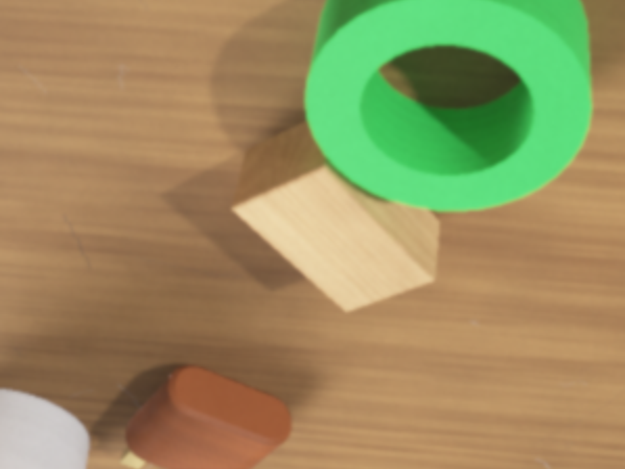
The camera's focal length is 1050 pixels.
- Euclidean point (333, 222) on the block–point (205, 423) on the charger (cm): 9.8
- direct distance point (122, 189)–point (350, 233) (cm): 6
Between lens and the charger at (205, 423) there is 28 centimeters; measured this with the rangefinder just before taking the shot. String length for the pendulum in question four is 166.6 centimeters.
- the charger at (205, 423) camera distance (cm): 28
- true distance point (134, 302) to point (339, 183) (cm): 8.9
